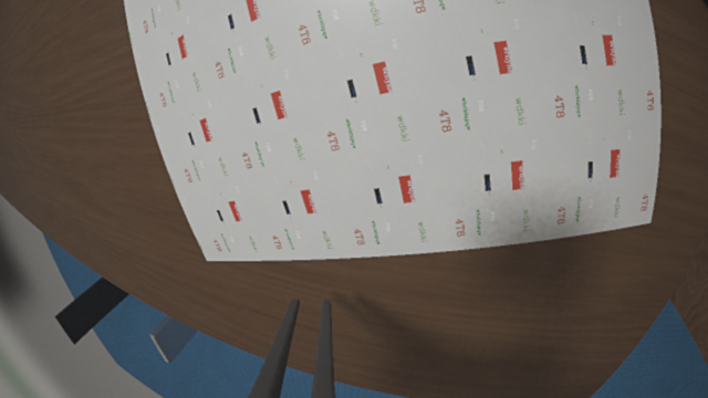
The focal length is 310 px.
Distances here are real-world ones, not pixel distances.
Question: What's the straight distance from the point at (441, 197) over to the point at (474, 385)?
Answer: around 0.165 m

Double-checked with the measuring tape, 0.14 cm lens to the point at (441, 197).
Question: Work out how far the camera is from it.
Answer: That 0.14 cm doesn't fit this picture. I'd estimate 0.143 m.

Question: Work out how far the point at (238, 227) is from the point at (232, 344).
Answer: around 0.151 m

